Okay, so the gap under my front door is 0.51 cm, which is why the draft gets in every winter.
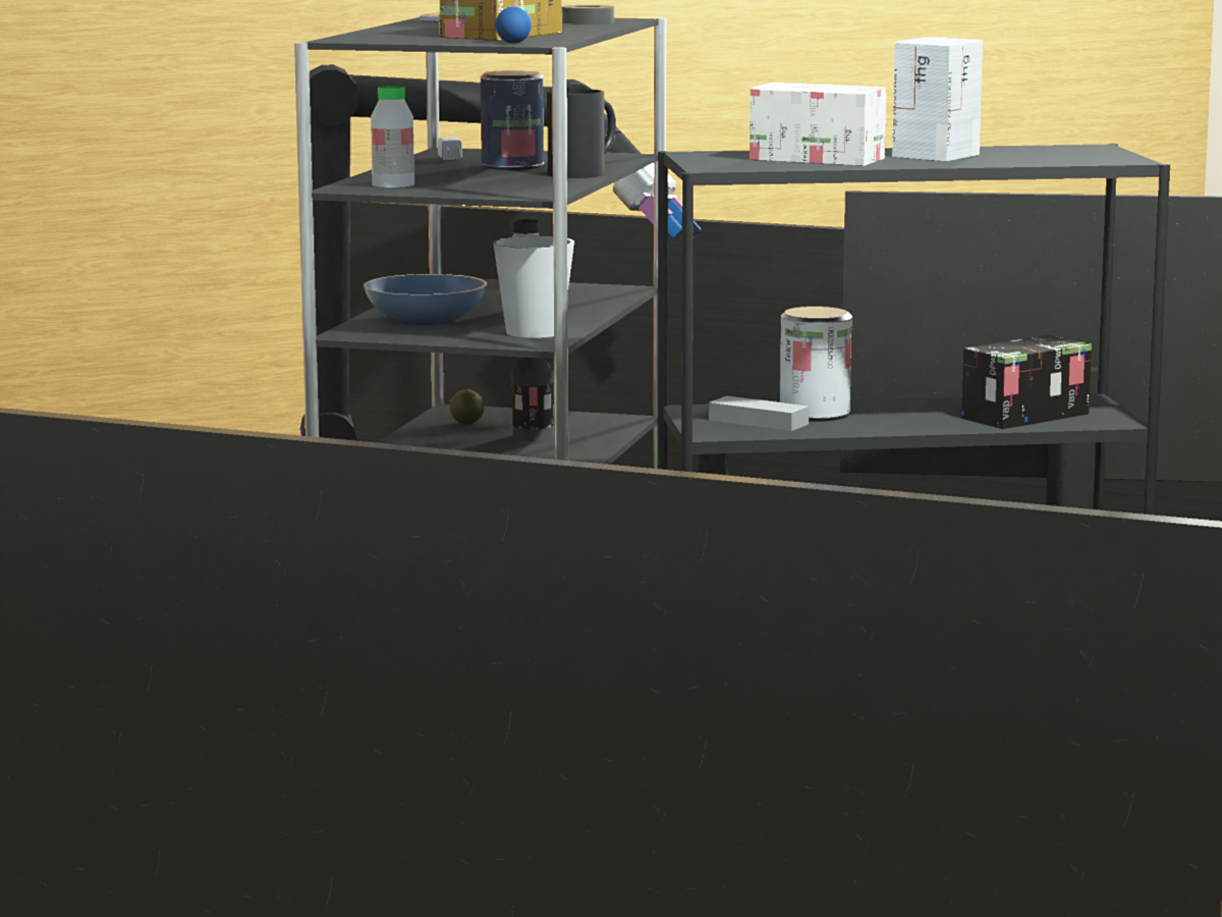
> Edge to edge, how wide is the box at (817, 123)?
8 cm
